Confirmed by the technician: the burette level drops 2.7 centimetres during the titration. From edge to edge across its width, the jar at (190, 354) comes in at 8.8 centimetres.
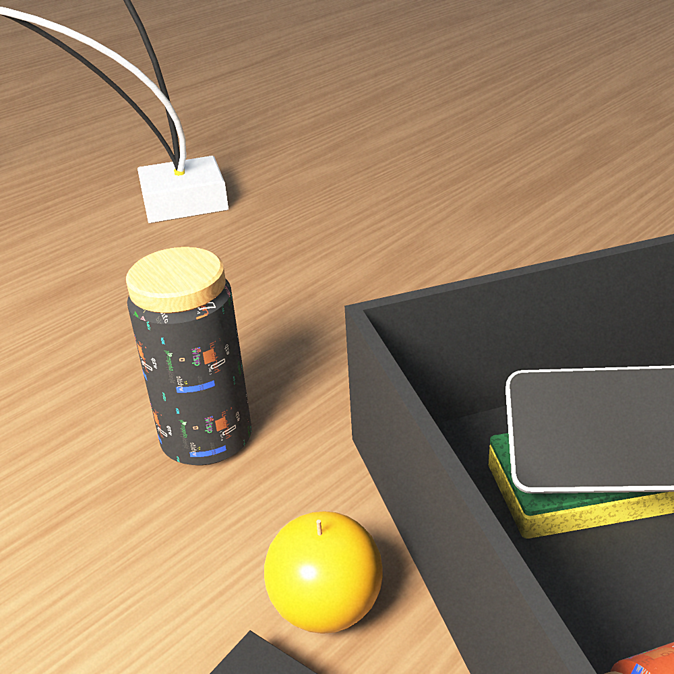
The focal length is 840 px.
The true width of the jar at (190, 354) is 8.8 centimetres.
